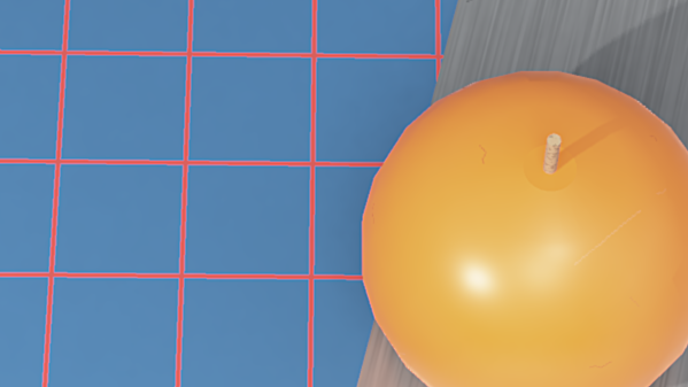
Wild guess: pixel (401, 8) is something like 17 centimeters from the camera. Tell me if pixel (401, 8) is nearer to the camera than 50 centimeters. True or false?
False.
